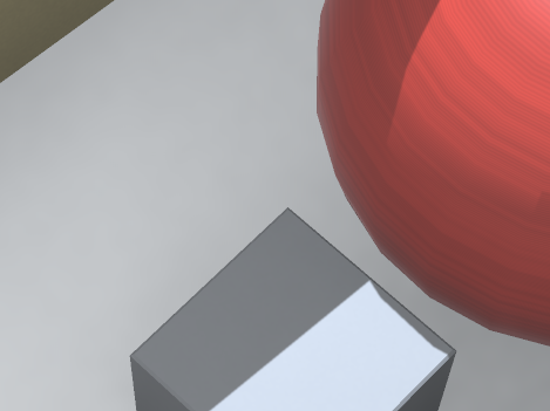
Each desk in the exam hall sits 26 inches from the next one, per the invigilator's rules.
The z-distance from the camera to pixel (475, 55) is 8.8 inches.
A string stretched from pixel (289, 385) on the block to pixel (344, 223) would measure 2 inches.
